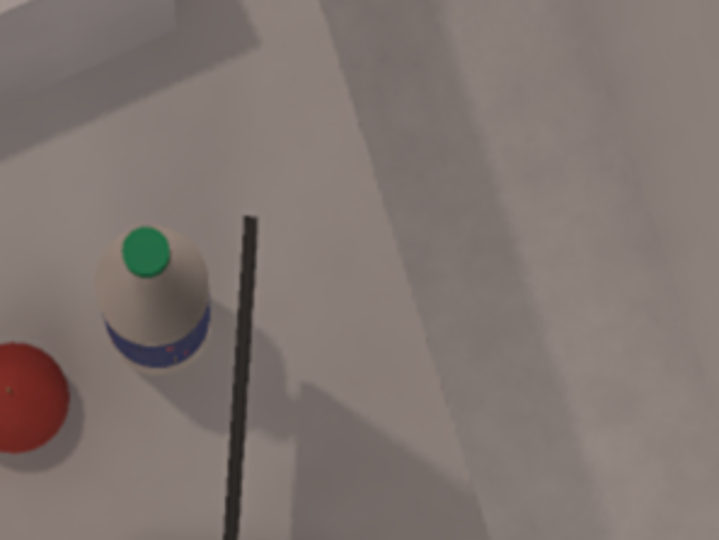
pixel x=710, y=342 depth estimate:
2.45m
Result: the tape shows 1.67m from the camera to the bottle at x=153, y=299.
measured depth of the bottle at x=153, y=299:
1.67m
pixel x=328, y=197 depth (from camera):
1.94m
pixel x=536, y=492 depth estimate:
2.62m
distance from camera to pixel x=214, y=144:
1.94m
